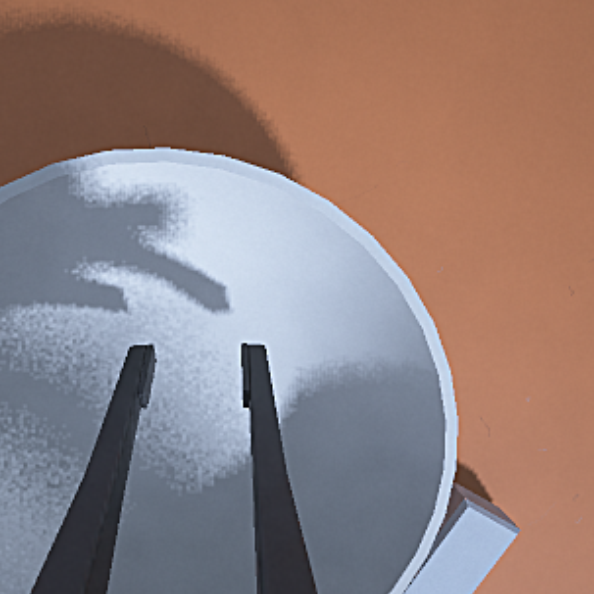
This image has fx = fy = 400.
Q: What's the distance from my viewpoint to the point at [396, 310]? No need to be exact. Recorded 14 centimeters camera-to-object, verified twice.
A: 14 centimeters
